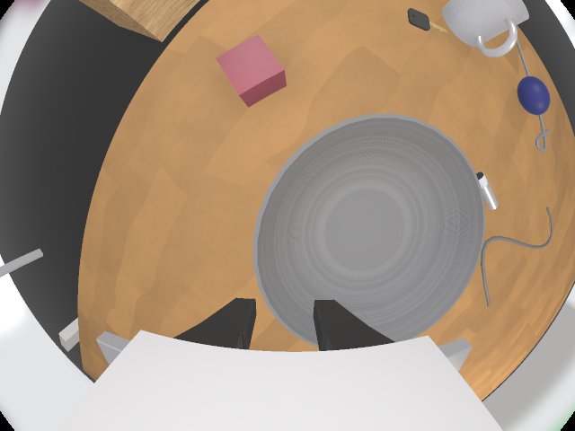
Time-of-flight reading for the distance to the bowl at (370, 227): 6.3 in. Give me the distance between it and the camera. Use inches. 6.3 in
